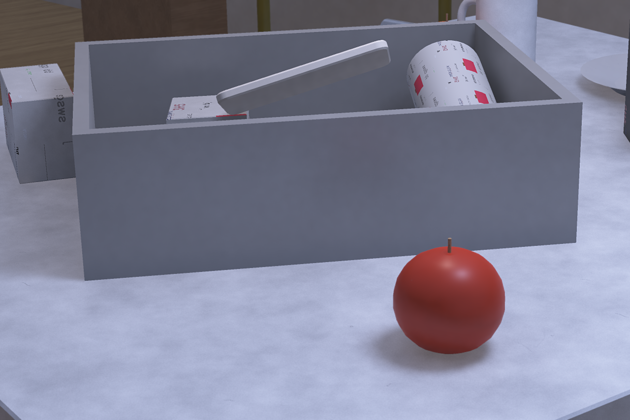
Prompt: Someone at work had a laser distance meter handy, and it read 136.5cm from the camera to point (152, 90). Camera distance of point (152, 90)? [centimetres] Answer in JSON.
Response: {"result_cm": 136.5}

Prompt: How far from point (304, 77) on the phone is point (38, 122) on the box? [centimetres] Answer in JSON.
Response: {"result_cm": 28.5}

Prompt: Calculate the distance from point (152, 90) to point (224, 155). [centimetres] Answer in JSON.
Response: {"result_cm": 29.2}

